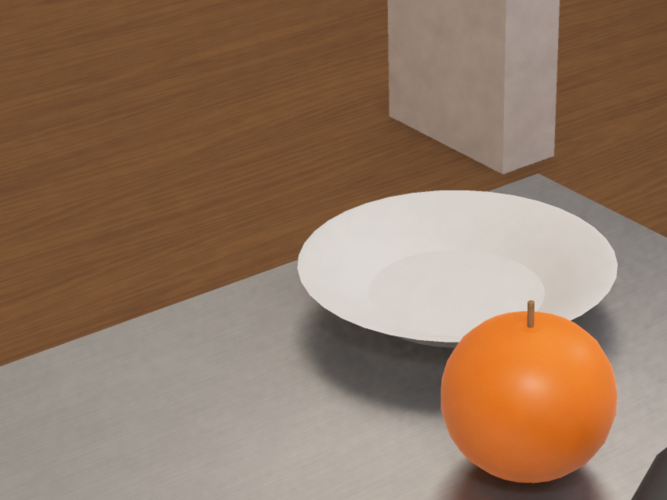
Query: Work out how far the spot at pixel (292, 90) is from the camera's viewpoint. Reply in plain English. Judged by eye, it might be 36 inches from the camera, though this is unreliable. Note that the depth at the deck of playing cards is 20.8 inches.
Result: The z-distance from the camera to the spot at pixel (292, 90) is 132.3 inches.
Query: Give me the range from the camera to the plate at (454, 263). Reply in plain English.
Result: The plate at (454, 263) sits 30.6 inches from the camera.
